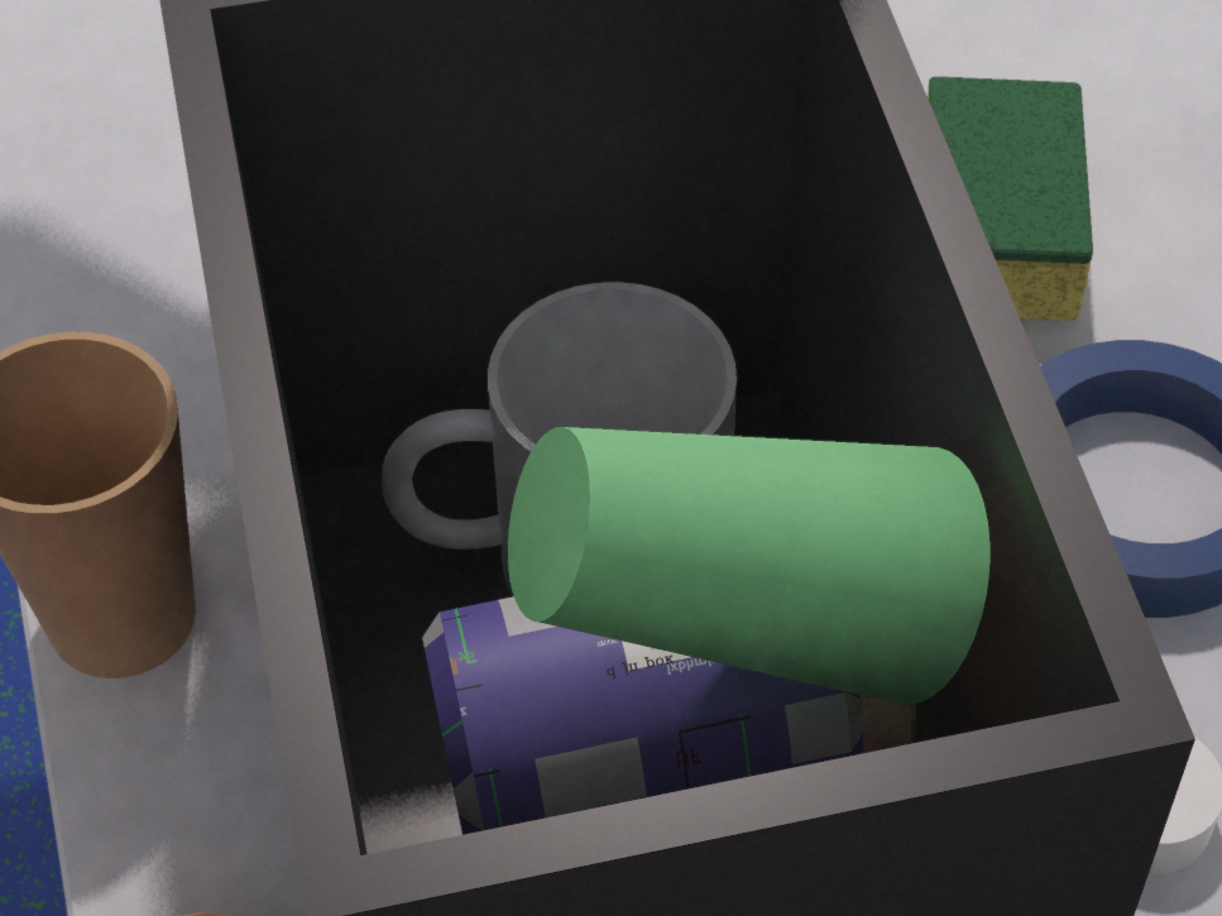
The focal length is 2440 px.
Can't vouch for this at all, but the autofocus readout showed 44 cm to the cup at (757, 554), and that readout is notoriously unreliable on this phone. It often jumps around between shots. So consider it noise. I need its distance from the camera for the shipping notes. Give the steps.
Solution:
Physical span ≈ 11.9 cm
Edge pixels: (508, 553), (987, 579)
Span in pixels = √((987 - 508)² + (579 - 553)²) = 480 px
Depth = focal length · physical span / span in pixels = 2440 · 11.9 / 480 = 60.5 cm
